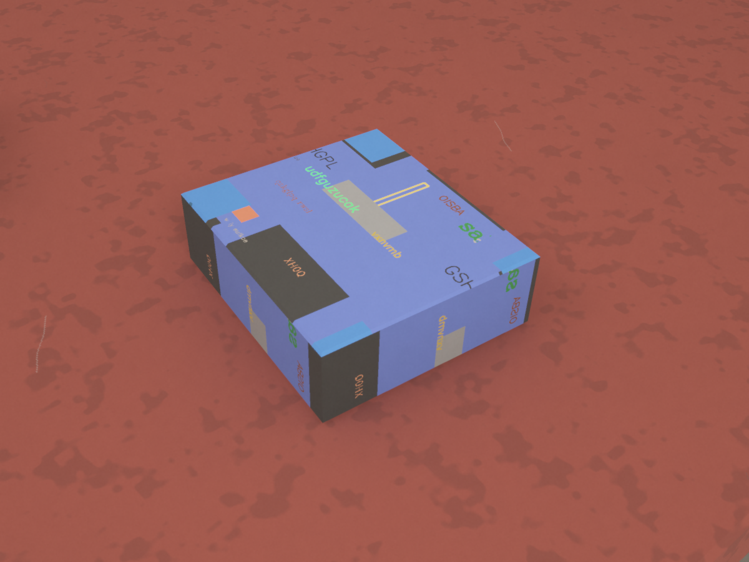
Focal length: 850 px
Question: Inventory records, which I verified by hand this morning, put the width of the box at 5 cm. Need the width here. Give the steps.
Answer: Real size = 5.0 cm, as given
So the width is 5.0 cm.
